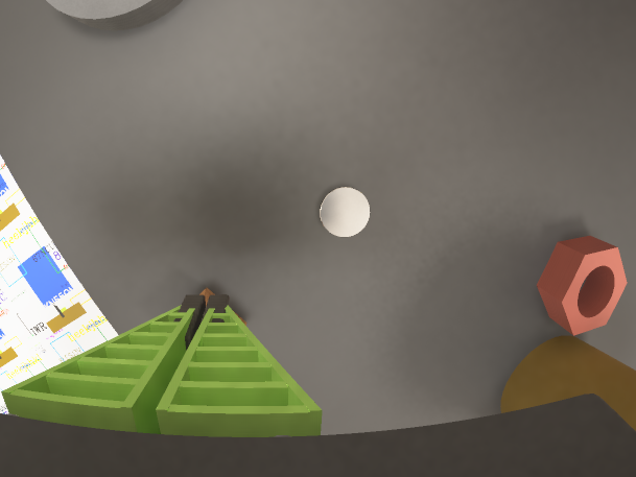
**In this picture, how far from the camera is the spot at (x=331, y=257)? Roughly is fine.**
16 cm

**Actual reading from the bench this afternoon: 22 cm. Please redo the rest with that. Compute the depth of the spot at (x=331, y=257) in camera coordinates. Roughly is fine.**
22 cm

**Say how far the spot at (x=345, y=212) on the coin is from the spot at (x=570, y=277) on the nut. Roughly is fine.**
14 cm

